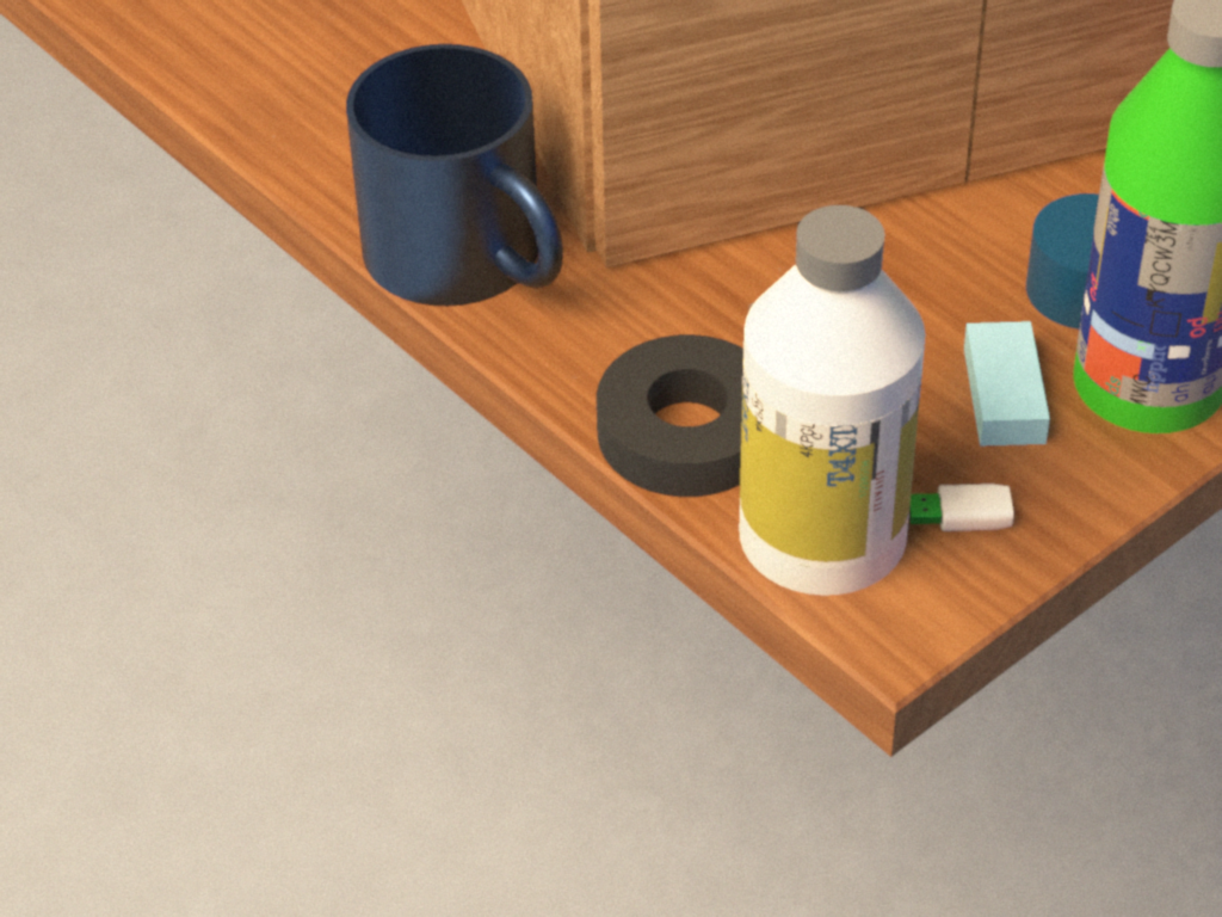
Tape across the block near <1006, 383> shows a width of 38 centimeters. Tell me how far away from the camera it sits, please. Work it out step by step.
38 centimeters can't be right, so I'll go by the picture.
Actual size ≈ 2.8 cm
Endpoints: (972, 389), (1041, 377)
Size in the image = √((1041 - 972)² + (389 - 377)²) = 70 px
Focal length ≈ 2680 px
Distance = focal length · actual size / size in the image = 2680 · 2.8 / 70 = 107.2 cm
